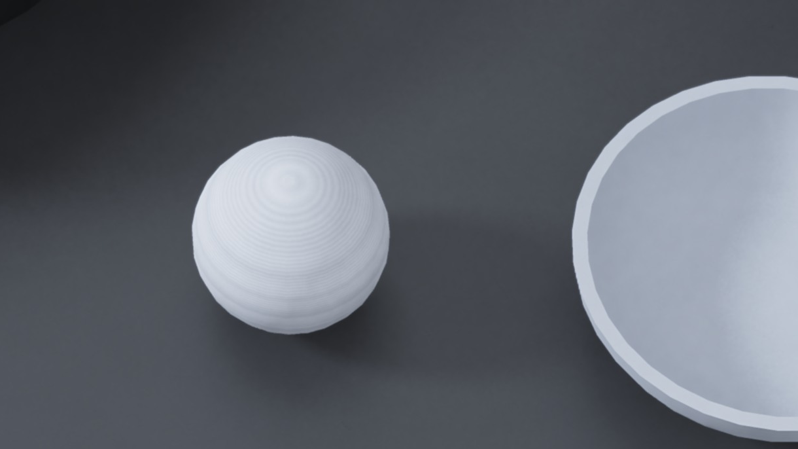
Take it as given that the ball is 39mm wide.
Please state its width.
39mm

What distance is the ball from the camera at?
618mm

